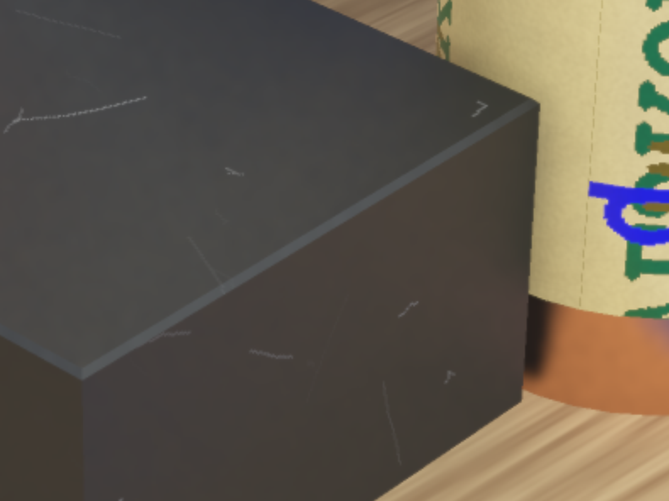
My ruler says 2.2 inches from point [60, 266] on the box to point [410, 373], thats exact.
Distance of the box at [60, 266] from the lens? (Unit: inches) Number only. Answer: 16.8
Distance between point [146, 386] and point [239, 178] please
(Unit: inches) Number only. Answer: 1.4
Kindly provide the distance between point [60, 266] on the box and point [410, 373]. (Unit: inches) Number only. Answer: 2.2
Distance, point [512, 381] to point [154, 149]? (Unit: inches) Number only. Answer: 2.5
